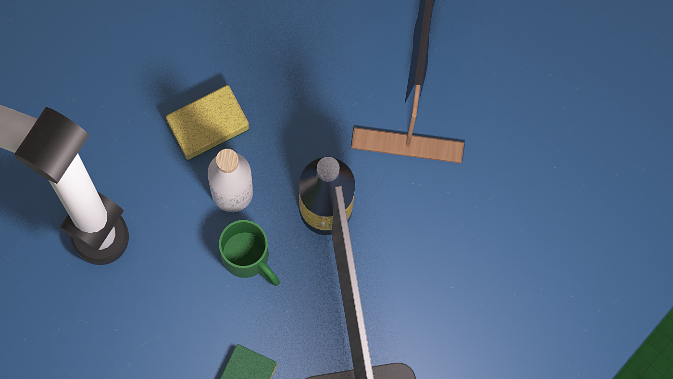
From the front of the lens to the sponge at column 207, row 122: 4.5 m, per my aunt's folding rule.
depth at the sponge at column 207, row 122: 4.5 m
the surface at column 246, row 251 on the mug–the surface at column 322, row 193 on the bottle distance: 0.34 m
